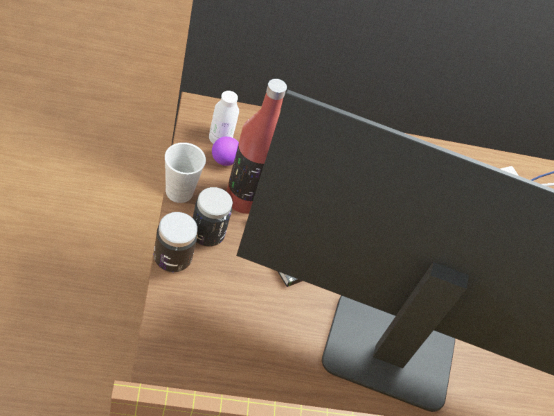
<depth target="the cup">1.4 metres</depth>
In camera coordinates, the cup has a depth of 1.4 metres.
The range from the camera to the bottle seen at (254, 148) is 1.28 metres.
